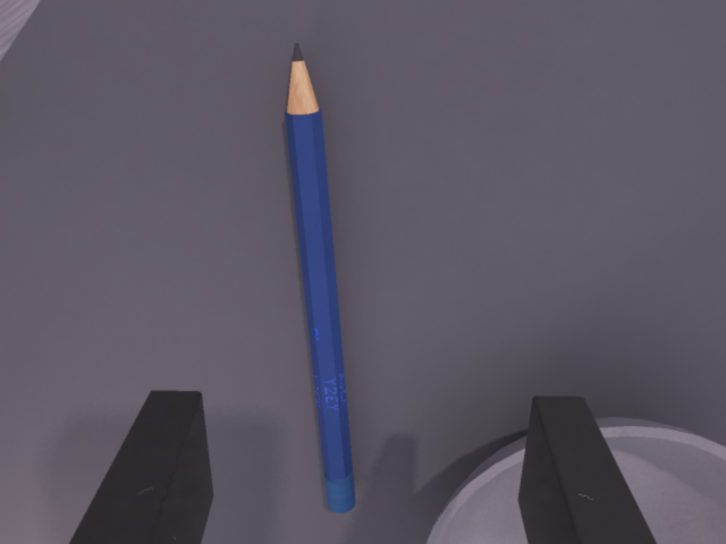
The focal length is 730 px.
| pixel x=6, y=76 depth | 17 centimeters |
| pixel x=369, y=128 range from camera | 17 centimeters |
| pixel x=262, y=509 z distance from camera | 22 centimeters |
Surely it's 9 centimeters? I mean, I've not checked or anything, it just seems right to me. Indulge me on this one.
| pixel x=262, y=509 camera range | 22 centimeters |
